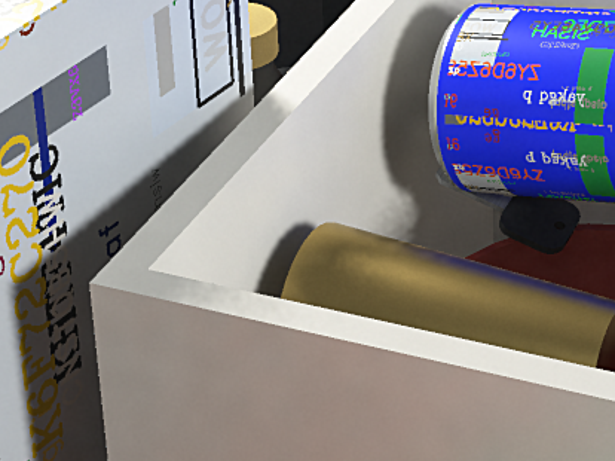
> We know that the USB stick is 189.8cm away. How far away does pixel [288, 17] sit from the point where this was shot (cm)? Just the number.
131.6
